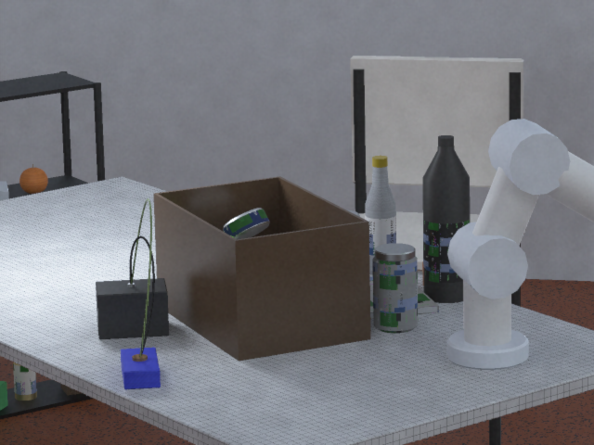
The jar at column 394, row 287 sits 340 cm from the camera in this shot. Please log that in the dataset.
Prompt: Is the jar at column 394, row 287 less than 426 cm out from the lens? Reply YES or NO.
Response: YES.

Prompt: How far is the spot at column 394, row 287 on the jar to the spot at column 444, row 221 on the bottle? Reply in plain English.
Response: Between the spot at column 394, row 287 on the jar and the spot at column 444, row 221 on the bottle, the distance is 16 cm.

